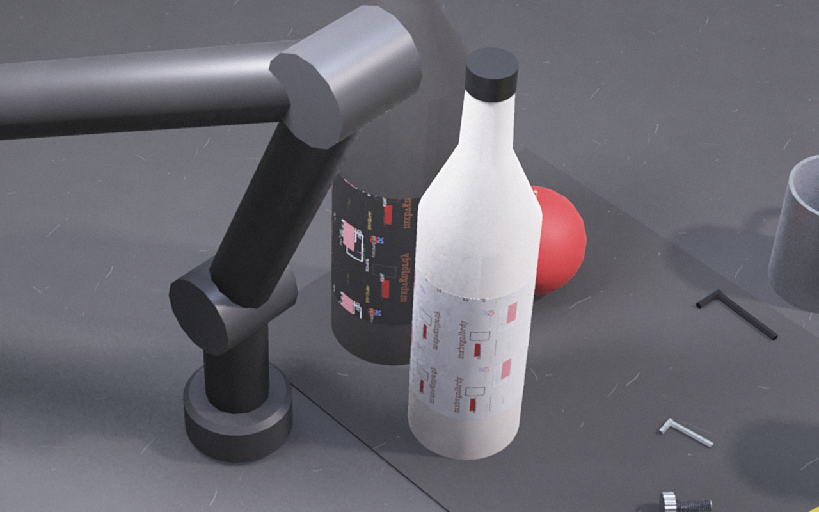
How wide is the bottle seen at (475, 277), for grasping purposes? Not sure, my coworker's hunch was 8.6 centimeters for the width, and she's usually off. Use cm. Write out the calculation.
Distance from the camera ~ 113.2 cm
Edges: (416, 250), (537, 256)
Size in the image = sqrt((537 - 416)**2 + (256 - 250)**2) = 121 px
Focal length ~ 1850 px
True size = distance from the camera * size in the image / focal length = 113.2 * 121 / 1850 = 7.4 cm
